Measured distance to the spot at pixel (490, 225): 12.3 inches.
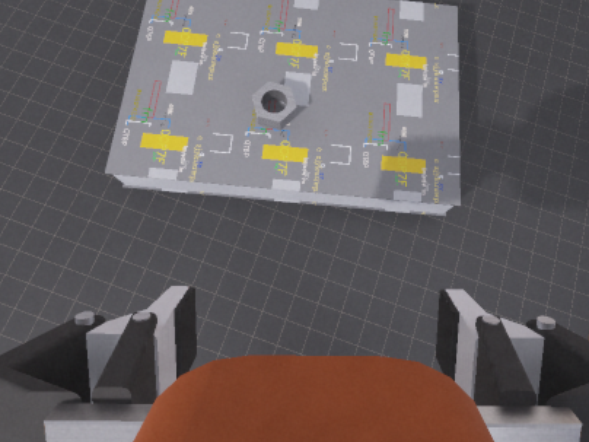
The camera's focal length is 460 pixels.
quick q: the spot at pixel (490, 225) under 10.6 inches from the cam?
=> no
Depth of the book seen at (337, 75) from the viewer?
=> approx. 11.9 inches
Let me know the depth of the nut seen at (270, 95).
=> approx. 11.5 inches
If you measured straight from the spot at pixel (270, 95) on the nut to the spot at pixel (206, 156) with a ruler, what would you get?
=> approx. 2.2 inches
